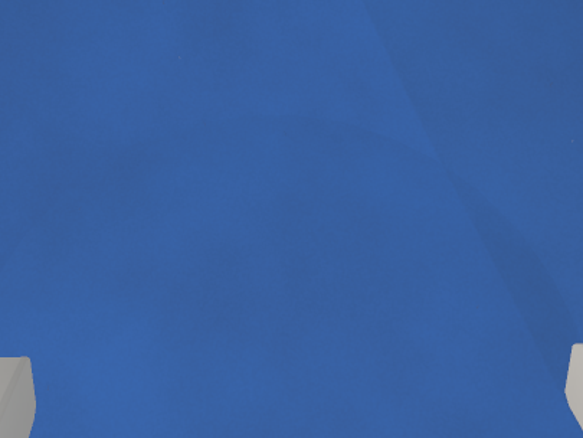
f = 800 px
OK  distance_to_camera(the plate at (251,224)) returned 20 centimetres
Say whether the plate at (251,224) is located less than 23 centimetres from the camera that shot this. yes
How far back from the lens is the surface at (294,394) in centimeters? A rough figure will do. 19 centimetres
